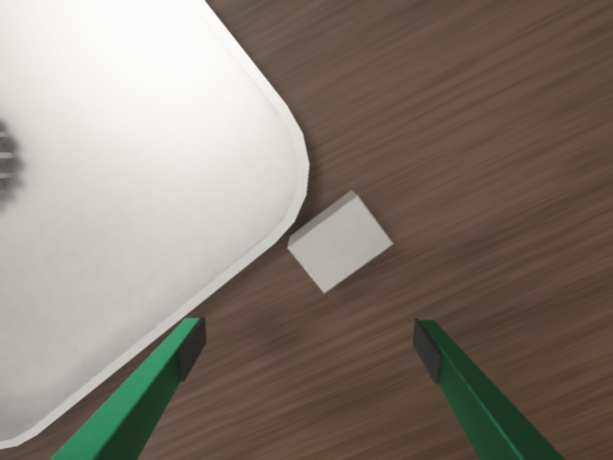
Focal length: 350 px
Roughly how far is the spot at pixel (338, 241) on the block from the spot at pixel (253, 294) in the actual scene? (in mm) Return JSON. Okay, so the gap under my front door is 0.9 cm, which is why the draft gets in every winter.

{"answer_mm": 59}

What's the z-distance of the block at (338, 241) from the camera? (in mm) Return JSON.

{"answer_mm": 151}

